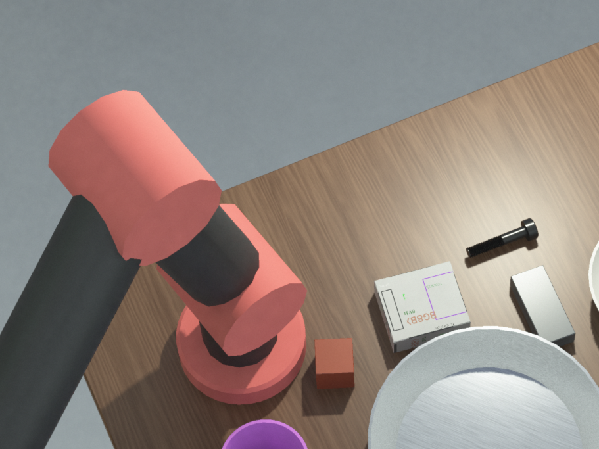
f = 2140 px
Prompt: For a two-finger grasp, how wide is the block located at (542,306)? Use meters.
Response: 0.04

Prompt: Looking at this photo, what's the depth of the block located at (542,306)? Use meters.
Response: 2.18

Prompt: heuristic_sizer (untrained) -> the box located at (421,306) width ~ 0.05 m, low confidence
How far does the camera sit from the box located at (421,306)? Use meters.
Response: 2.17

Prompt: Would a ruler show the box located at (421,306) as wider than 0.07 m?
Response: Yes

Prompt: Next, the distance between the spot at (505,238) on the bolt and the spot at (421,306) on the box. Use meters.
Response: 0.12

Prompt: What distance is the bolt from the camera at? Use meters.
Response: 2.22

